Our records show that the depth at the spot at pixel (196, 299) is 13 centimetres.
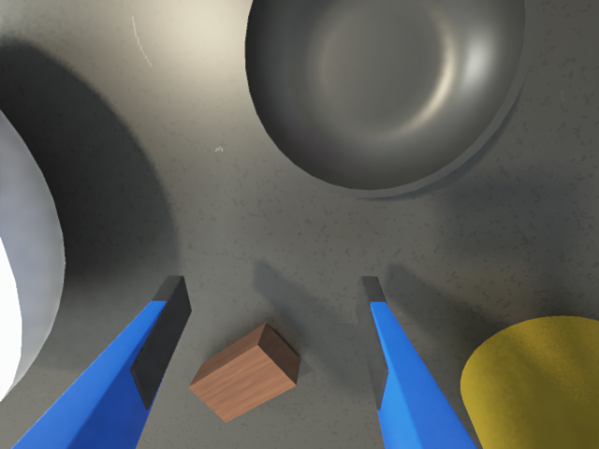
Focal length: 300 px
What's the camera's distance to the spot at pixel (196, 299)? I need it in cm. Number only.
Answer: 13
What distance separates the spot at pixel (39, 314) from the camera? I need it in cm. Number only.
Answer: 9
